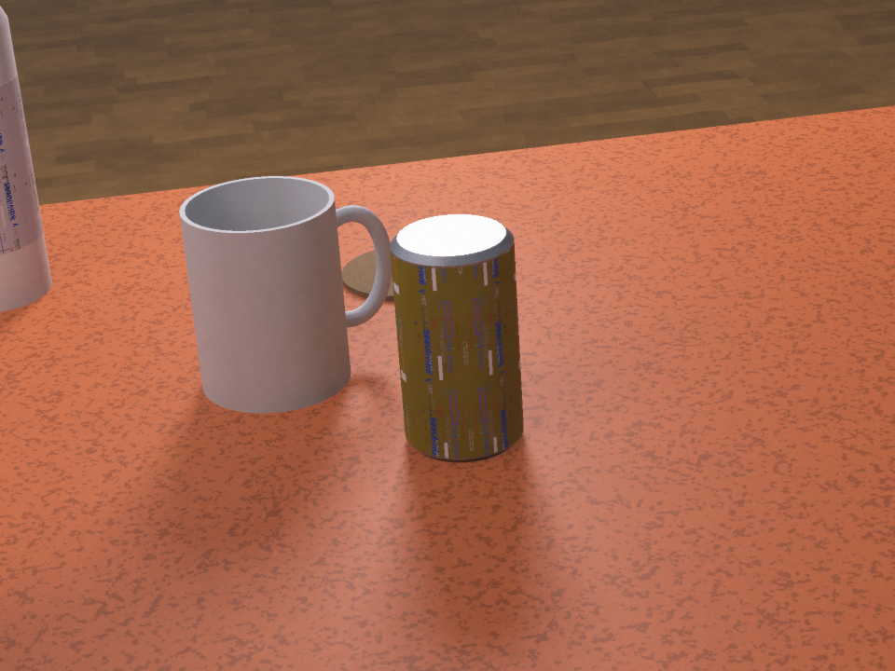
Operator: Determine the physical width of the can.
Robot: 65 mm
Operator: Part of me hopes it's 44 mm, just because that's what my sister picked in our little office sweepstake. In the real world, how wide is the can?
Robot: 65 mm
